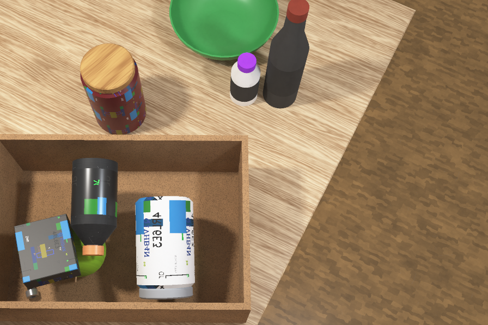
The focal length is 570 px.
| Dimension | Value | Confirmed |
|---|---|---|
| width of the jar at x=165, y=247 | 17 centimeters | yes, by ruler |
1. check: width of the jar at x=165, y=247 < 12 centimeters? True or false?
False
